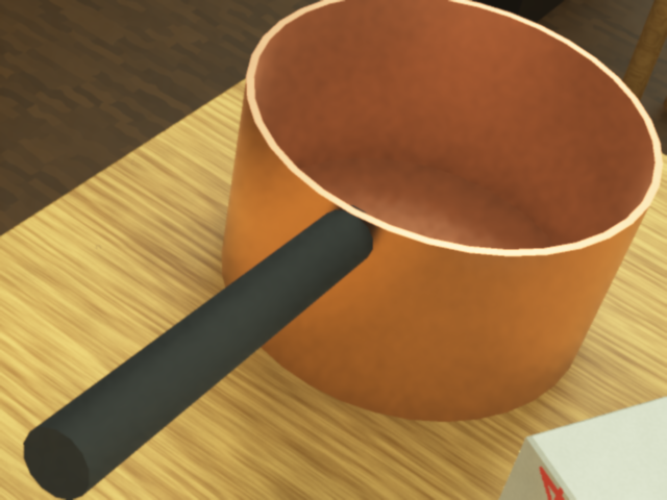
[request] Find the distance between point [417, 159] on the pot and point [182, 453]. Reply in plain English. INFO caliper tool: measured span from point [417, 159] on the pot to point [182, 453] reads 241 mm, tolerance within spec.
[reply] Measured in 3D, the distance from point [417, 159] on the pot to point [182, 453] is 241 mm.
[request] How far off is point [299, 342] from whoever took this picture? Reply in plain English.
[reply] Along the camera's viewing axis, point [299, 342] is 607 mm out.
